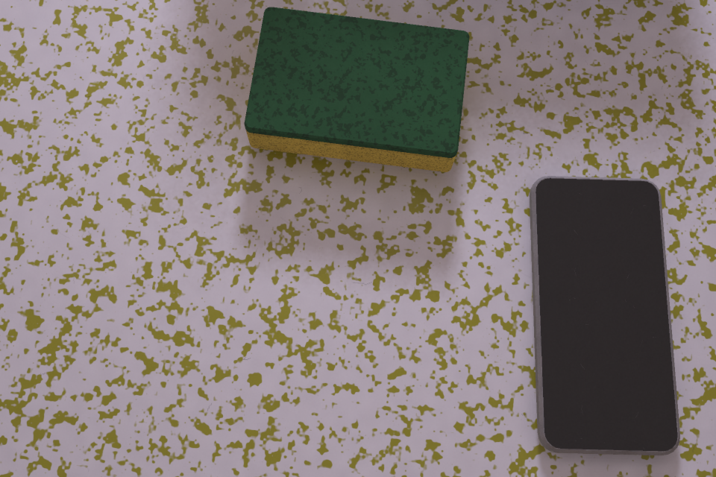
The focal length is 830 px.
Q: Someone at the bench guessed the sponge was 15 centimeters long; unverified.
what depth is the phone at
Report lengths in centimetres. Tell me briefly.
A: Roughly 42.9 centimetres.
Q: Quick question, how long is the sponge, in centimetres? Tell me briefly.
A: around 11.2 centimetres
